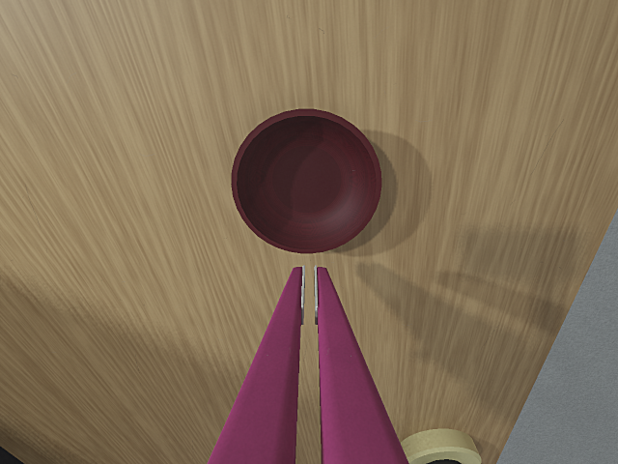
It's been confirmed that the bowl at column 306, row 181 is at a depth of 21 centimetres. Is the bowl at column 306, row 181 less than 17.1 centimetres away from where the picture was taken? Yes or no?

no

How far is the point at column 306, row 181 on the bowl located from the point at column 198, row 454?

about 50.5 centimetres

